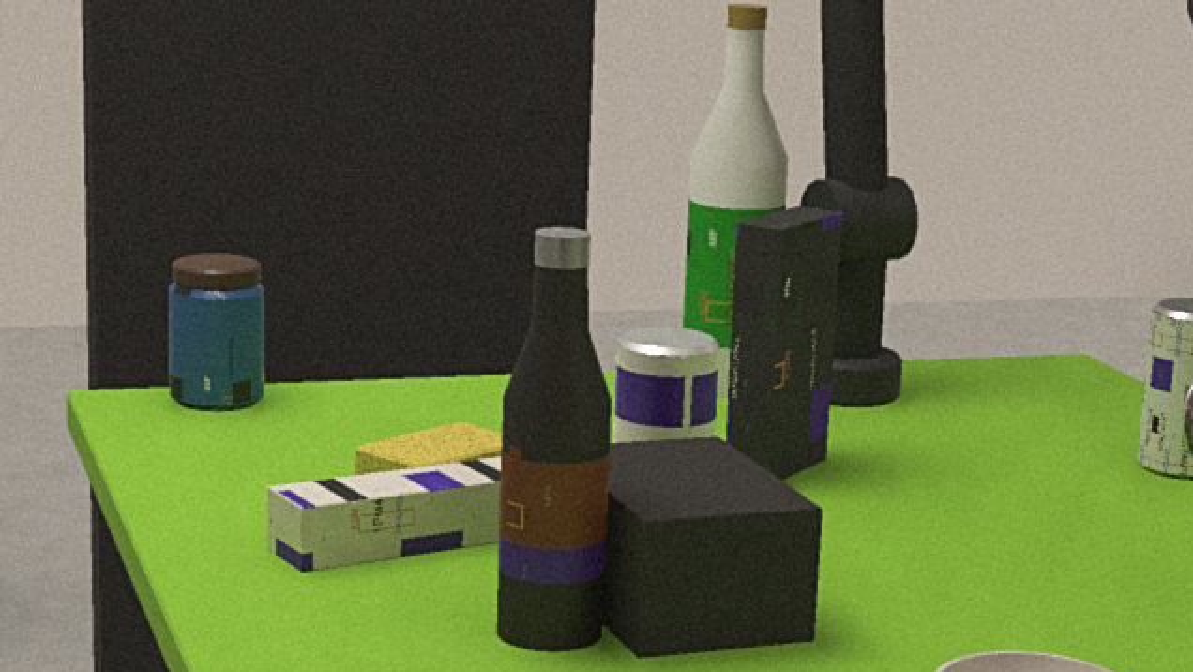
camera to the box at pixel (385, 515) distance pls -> Roughly 1.52 meters
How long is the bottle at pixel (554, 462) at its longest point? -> Roughly 0.24 meters
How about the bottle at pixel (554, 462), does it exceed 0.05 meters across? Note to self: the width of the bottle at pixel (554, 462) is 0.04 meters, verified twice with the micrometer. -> No
